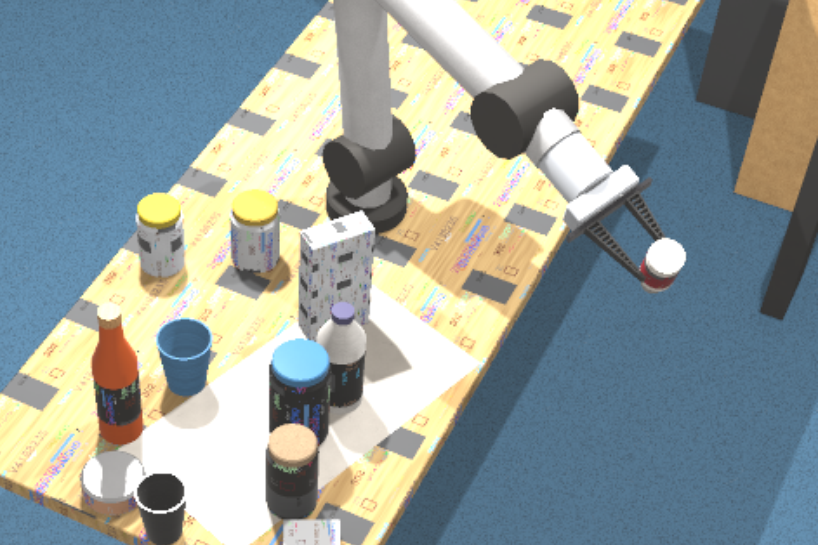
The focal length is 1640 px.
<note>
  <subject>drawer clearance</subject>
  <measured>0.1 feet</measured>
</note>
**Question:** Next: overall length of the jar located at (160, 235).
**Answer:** ~0.4 feet

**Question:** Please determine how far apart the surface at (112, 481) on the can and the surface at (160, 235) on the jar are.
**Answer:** ~1.3 feet

